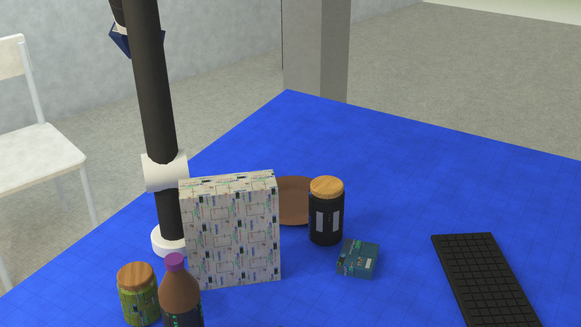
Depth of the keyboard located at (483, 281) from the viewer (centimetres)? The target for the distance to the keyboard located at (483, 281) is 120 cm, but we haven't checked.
111.9 cm

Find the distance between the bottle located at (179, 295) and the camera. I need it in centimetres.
90.1 cm

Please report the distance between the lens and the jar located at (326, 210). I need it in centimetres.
117.7 cm

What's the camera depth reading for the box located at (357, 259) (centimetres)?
116.4 cm

